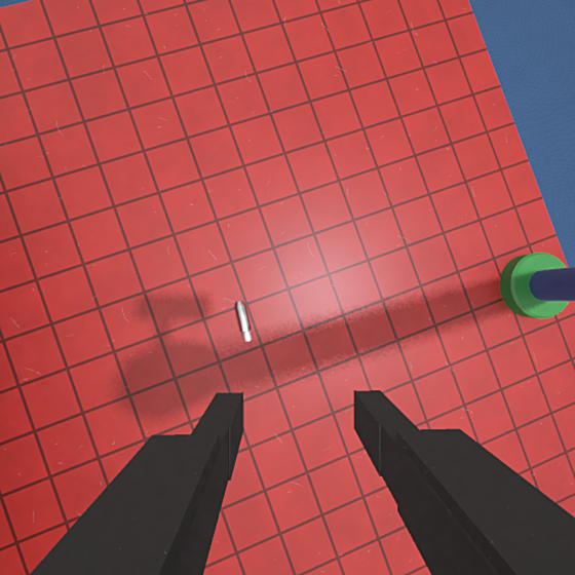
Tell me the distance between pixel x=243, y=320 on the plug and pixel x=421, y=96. Approx. 40 cm.
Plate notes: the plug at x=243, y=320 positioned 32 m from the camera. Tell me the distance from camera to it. Roughly 32 cm. The 32 m figure must have the wrong number or unit.
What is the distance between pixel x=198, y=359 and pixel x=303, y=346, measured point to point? Approx. 13 cm.
